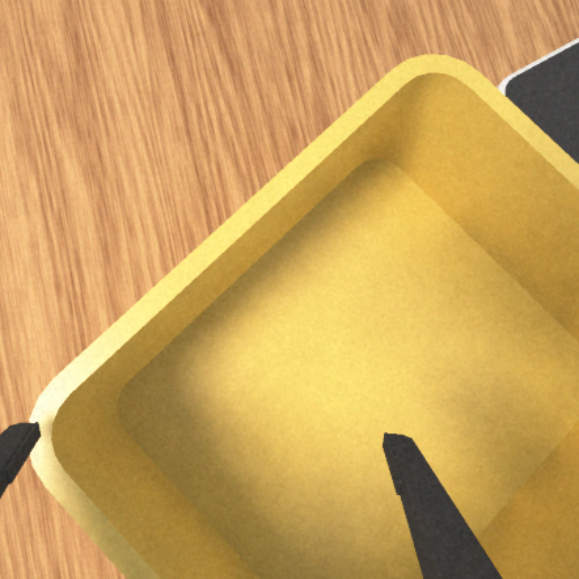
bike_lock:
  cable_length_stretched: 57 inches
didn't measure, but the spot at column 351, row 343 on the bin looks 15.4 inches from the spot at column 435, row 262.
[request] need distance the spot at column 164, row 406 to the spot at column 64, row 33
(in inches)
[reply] 6.3 inches
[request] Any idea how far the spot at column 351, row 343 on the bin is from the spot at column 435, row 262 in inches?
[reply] 1.9 inches
